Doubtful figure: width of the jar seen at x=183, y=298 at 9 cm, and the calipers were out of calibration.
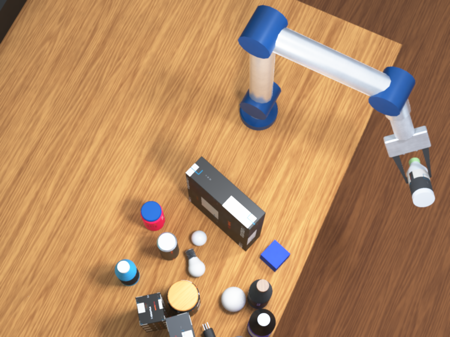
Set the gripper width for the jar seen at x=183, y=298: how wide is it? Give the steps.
Depth ≈ 201.1 cm
Edge pixels: (166, 295), (200, 300)
Size in pixels = √((200 - 166)² + (300 - 295)²) = 34 px
Focal length ≈ 790 px
True size = depth × size in pixels / focal length = 201.1 × 34 / 790 = 8.7 cm
